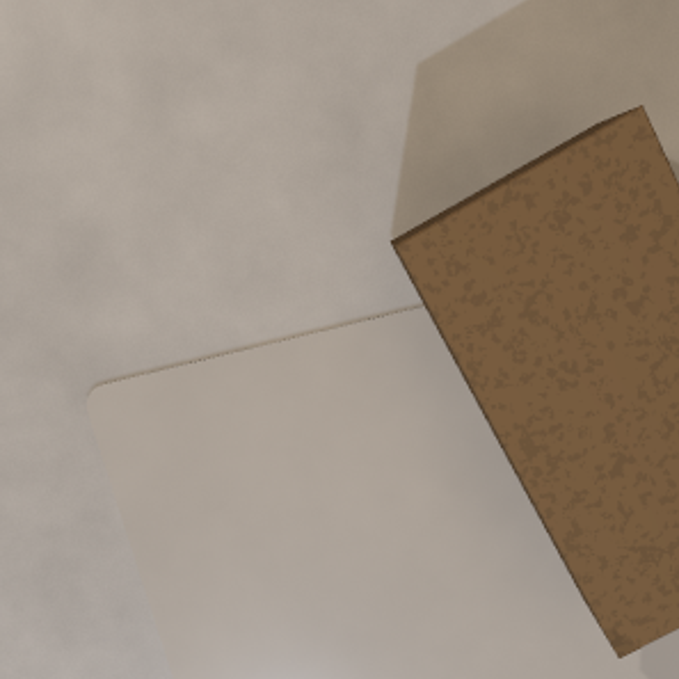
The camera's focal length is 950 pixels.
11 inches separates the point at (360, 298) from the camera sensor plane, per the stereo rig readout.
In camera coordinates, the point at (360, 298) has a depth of 11 inches.
